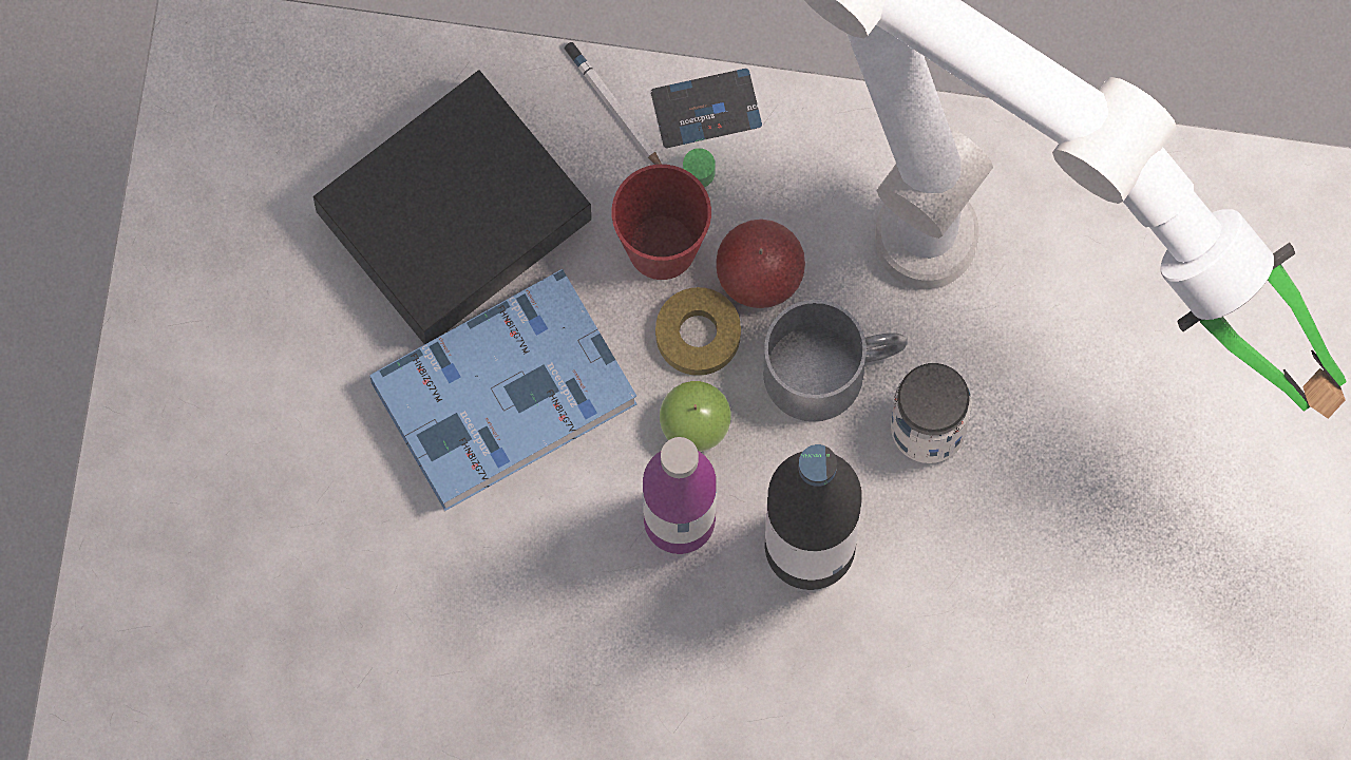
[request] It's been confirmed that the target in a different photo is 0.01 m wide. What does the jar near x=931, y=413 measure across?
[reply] 0.06 m
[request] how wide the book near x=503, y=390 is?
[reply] 0.13 m
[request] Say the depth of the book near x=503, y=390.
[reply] 5.21 m
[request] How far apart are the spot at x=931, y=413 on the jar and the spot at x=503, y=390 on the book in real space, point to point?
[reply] 0.36 m
